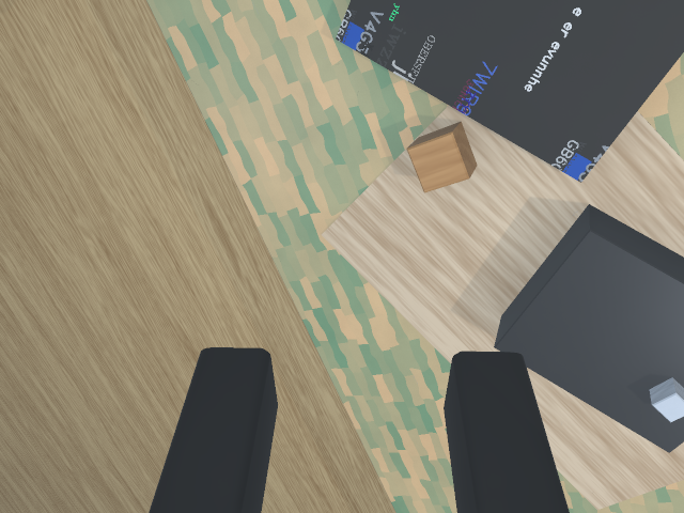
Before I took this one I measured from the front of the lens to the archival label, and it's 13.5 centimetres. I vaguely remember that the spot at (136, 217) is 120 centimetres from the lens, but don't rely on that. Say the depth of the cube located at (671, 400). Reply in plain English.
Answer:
It's 33 centimetres away.
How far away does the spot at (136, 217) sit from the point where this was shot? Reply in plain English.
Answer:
Roughly 140.5 centimetres.
